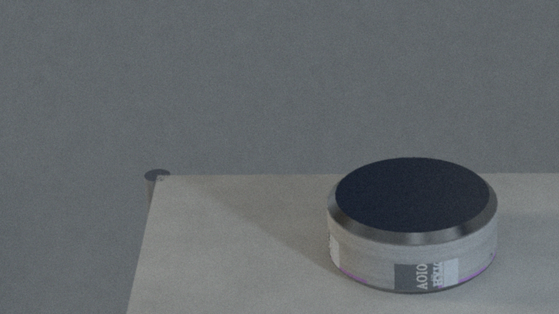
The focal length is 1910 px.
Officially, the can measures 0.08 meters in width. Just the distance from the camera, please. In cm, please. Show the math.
Actual size ≈ 8.0 cm (as stated)
Edges: (328, 225), (496, 225)
Apparent size = 496 - 328 = 168 px
Depth = focal length * actual size / apparent size = 1910 * 8.0 / 168 = 91.0 cm
